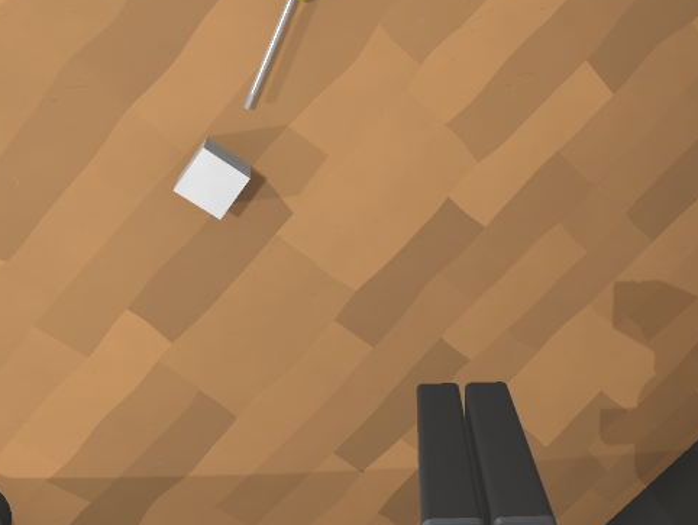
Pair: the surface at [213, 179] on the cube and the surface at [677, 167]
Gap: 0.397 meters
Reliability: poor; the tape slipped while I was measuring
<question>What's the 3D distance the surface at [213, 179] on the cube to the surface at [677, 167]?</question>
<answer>~0.348 meters.</answer>
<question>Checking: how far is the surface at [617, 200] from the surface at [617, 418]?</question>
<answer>~0.214 meters.</answer>
